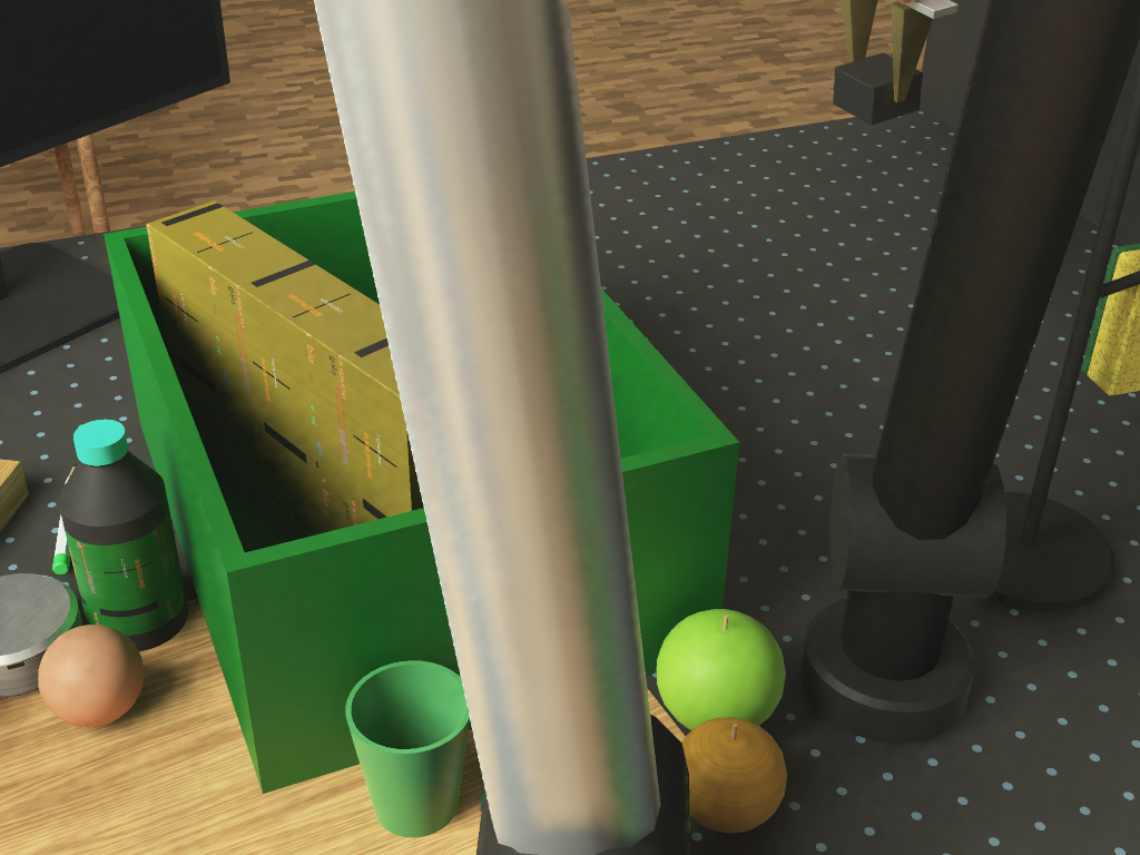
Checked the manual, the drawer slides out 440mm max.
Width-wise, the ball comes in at 60mm.
